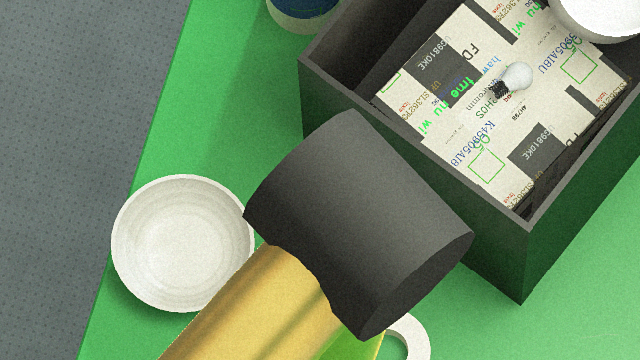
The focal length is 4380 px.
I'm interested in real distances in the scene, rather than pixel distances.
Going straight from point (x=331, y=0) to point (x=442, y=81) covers 0.11 m.
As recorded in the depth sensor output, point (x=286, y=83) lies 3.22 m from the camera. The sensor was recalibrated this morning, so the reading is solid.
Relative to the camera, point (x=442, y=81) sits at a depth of 3.13 m.
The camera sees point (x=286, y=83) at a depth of 3.22 m.
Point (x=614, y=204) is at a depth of 3.19 m.
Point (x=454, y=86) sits 3.13 m from the camera.
